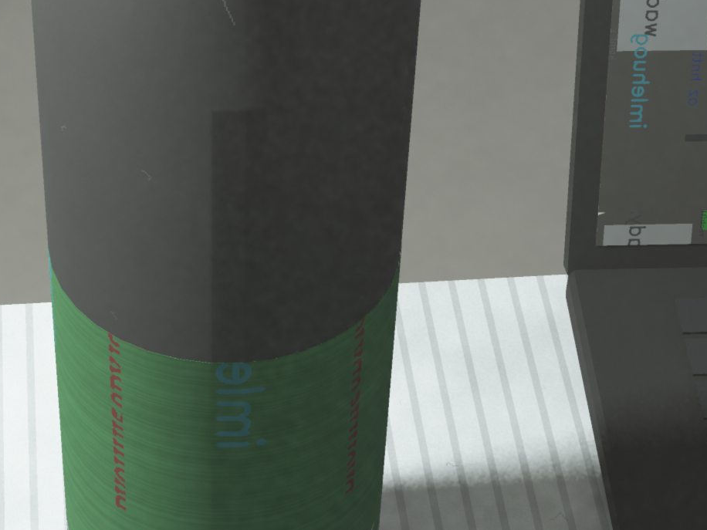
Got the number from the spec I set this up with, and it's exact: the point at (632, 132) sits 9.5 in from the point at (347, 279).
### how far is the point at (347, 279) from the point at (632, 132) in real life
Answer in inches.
9.5

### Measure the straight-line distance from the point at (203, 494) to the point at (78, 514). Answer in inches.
2.1

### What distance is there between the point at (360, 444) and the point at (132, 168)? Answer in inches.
4.7

